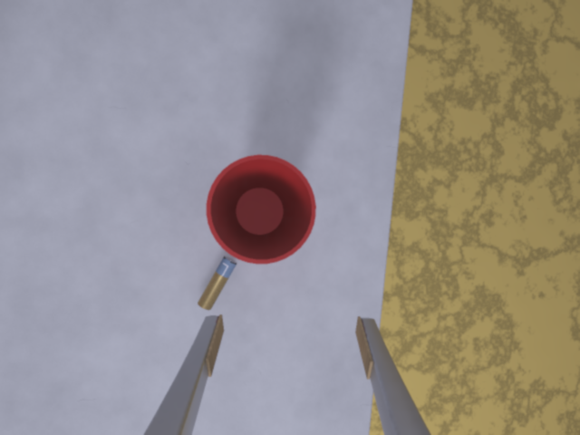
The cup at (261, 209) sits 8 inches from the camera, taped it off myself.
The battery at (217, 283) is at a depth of 8 inches.
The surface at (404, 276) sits 32 inches from the camera.
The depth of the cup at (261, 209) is 8 inches.
